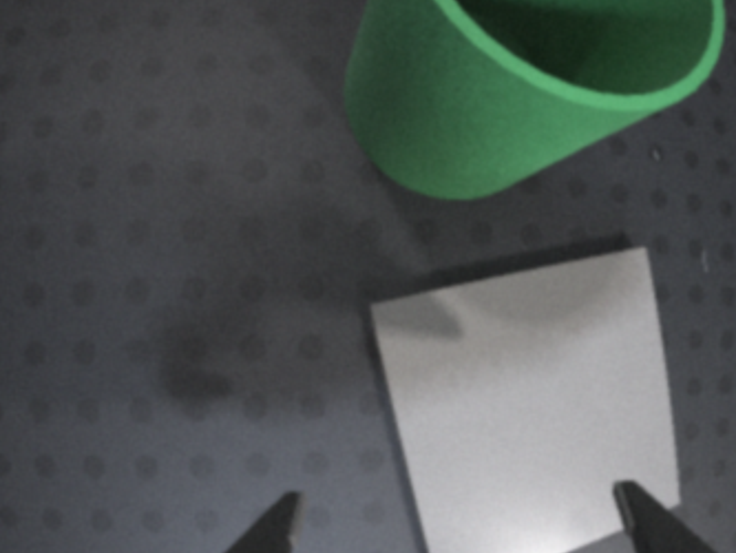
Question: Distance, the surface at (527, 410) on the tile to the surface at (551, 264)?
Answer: 2 inches.

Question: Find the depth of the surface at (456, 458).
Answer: 6.7 inches.

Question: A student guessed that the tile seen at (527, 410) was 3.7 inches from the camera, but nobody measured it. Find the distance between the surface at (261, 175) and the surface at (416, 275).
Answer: 2.3 inches.

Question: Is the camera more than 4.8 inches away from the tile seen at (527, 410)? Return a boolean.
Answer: True

